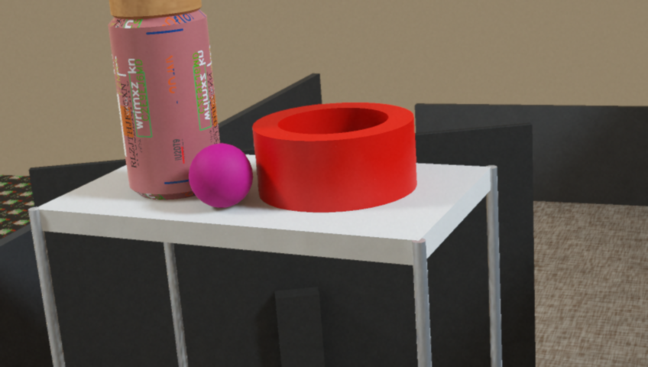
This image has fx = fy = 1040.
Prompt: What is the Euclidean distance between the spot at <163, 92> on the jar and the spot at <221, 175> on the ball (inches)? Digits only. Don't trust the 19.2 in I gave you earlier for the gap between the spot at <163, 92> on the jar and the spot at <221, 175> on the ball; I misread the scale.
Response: 2.9

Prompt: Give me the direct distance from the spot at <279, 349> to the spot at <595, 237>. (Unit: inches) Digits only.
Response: 42.9

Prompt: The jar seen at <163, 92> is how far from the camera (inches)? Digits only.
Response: 27.4

